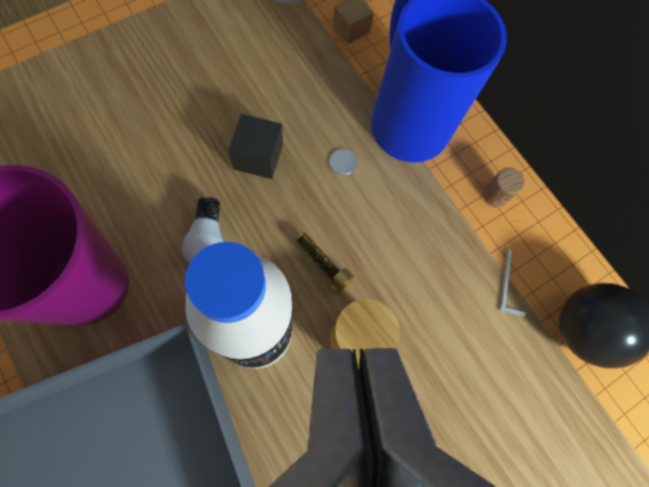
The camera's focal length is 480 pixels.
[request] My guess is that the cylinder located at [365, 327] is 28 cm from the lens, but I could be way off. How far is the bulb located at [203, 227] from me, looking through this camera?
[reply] The camera is 33 cm from the bulb located at [203, 227].
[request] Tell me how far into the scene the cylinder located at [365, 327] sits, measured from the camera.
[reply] About 29.8 cm from the camera.
